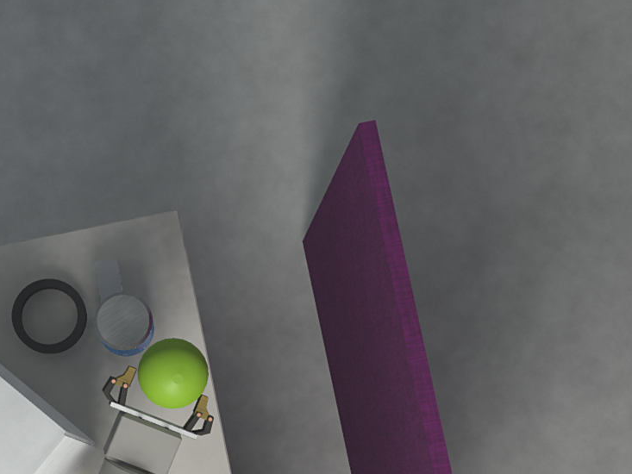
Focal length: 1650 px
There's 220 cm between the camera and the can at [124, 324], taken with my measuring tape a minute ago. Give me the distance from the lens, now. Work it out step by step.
Depth = 220.0 cm (as stated)
There's nothing to calculate: the depth is 220.0 cm.
